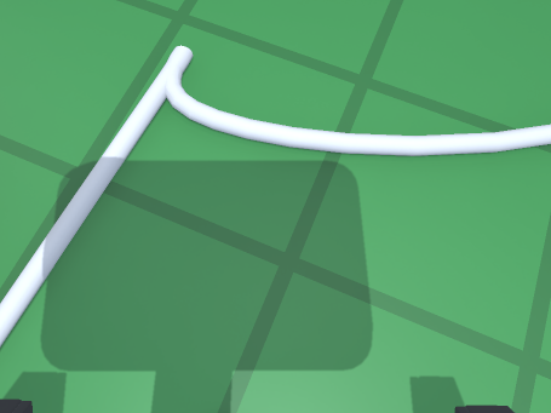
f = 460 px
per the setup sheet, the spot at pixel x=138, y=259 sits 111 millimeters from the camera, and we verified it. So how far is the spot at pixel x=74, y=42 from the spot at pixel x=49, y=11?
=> 16 millimeters
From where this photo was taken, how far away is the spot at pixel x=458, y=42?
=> 144 millimeters
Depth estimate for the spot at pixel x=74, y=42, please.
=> 135 millimeters
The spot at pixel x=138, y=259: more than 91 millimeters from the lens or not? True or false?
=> true
